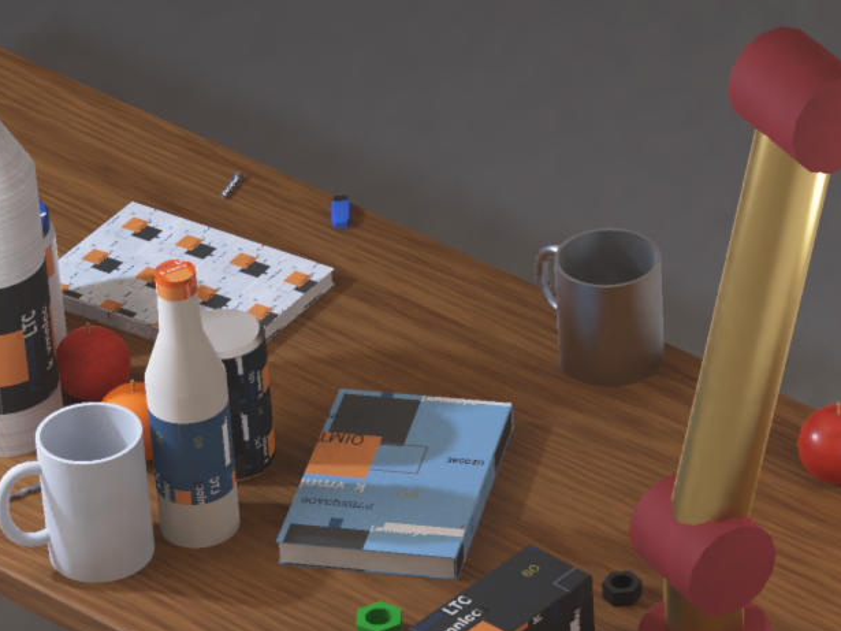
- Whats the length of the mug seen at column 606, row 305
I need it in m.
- approx. 0.13 m
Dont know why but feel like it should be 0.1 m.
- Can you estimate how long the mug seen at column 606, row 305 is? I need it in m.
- approx. 0.13 m
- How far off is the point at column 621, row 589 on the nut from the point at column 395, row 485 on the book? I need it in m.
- approx. 0.21 m
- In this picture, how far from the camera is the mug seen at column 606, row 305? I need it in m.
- approx. 3.93 m
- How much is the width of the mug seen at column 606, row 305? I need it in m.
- approx. 0.09 m
